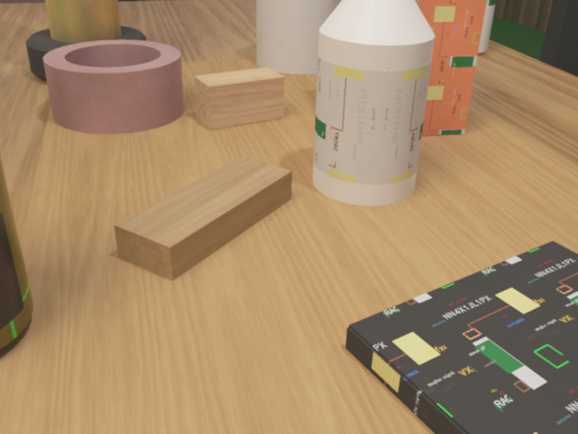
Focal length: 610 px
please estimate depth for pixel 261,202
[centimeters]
35.6 cm
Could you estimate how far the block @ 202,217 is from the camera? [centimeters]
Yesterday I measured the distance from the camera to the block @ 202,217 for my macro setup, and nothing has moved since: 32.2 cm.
32.2 cm
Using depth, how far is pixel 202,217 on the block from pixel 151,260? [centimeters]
3.5 cm
